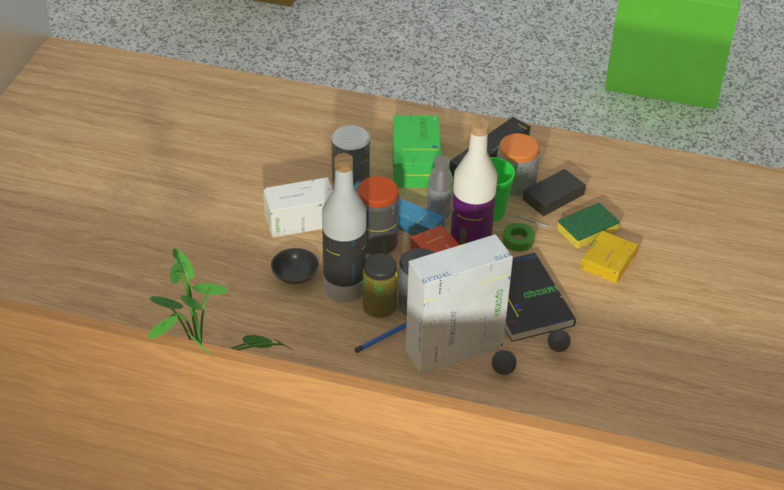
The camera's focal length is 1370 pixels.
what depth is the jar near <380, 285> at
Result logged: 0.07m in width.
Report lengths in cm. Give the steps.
True span = 7.0 cm (your figure)
Opposite edges: (362, 285), (397, 285)
Span in pixels = 397 - 362 = 35 px
Distance = focal length * true span / span in pixels = 1370 * 7.0 / 35 = 274.0 cm
